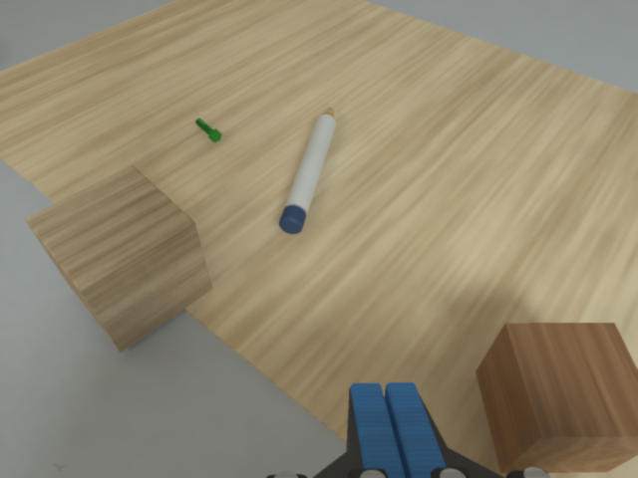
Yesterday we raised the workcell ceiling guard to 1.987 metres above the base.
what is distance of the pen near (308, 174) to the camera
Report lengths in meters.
0.215 metres or so.
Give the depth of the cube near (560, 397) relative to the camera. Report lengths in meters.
Approximately 0.124 metres.
